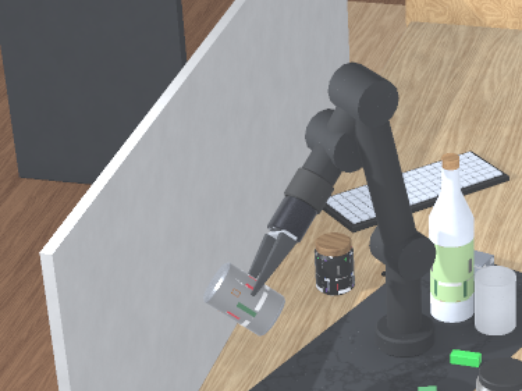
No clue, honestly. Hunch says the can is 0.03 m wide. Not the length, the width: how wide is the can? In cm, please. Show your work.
Distance from the camera ≈ 312.3 cm
Edge pixels: (232, 318), (256, 280)
Span in pixels = √((256 - 232)² + (318 - 280)²) = 45 px
Focal length ≈ 2000 px
Physical span = distance from the camera × span in pixels / focal length = 312.3 × 45 / 2000 = 7.0 cm
